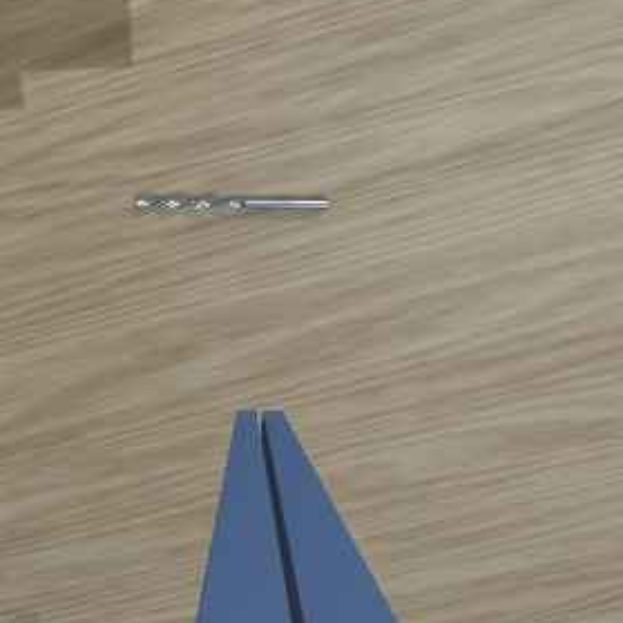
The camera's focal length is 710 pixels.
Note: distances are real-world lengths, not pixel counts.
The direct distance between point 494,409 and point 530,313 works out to 44 millimetres.
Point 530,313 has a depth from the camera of 274 millimetres.
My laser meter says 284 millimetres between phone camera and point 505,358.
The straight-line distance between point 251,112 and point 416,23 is 54 millimetres.
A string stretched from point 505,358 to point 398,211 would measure 79 millimetres.
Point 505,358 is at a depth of 284 millimetres.
